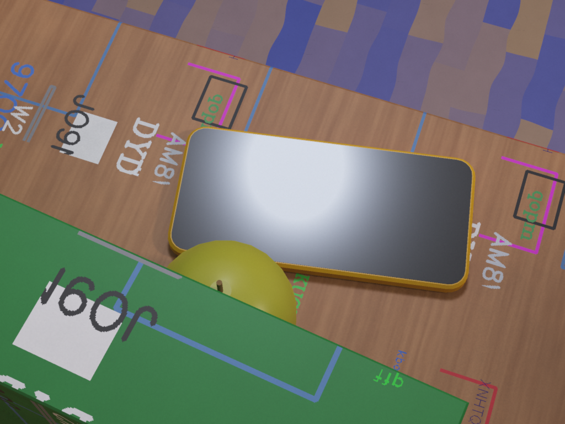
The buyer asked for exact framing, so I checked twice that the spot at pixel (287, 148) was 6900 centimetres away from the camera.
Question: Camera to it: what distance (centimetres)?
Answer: That 6900 centimetres doesn't fit this picture. I'd estimate 55.5 centimetres.

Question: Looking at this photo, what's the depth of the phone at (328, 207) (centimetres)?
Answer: around 54.2 centimetres

